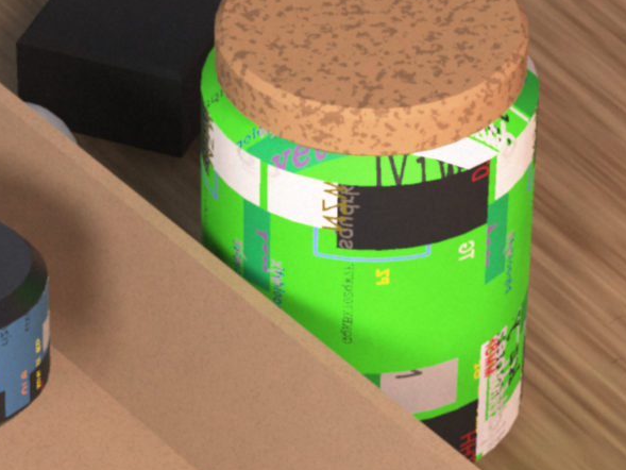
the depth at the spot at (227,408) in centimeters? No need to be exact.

113 centimetres.

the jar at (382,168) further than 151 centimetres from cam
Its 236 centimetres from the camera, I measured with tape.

Yes.

